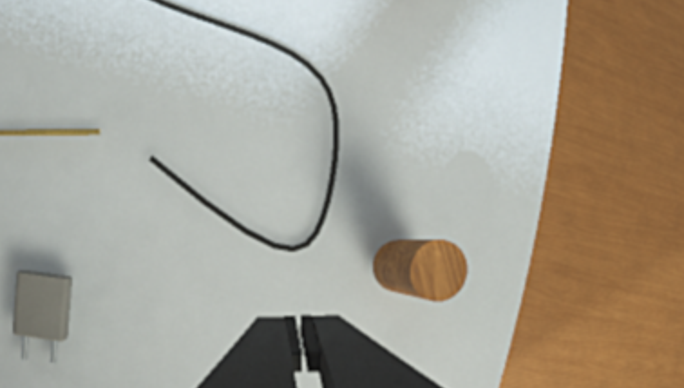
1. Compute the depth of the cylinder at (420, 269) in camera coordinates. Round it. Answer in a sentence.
The depth is 35 centimetres.
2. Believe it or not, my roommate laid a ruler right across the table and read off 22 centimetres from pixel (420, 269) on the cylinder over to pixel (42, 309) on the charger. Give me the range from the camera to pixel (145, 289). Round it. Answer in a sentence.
It's 37 centimetres away.
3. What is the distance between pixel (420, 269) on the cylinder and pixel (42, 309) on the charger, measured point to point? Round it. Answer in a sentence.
I get 22 centimetres.
